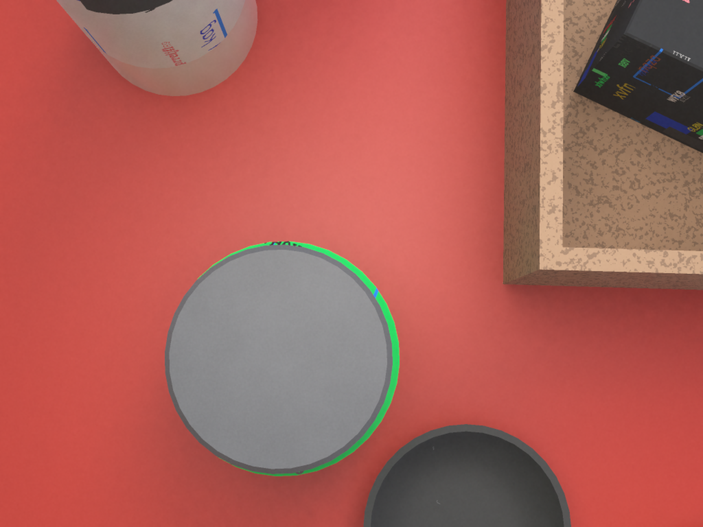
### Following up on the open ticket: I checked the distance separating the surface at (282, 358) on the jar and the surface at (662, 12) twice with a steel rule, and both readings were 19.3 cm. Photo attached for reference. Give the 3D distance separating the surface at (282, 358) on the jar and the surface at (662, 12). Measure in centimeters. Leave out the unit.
19.3

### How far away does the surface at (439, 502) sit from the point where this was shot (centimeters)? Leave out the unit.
37.4

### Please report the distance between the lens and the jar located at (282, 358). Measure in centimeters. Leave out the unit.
29.1

